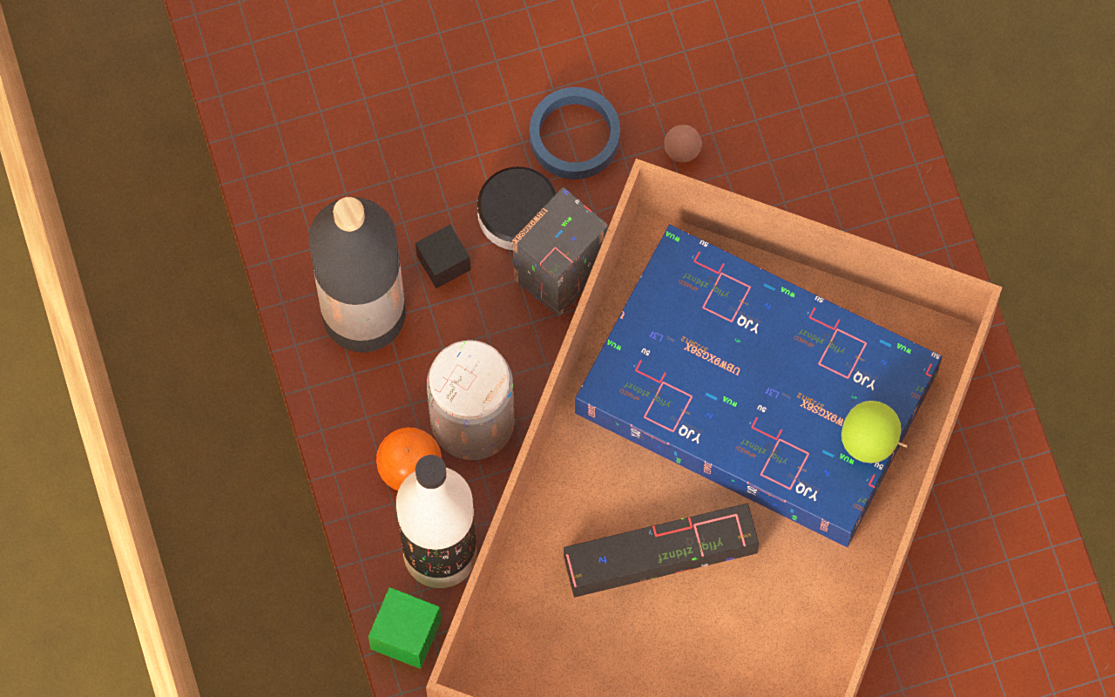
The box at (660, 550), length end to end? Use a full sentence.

The longest visible dimension of the box at (660, 550) is 0.2 meters.

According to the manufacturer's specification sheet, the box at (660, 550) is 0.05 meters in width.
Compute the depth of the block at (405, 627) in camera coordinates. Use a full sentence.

The camera sees the block at (405, 627) at a depth of 4.26 meters.

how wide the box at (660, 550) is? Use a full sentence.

Width-wise, the box at (660, 550) comes in at 0.05 meters.

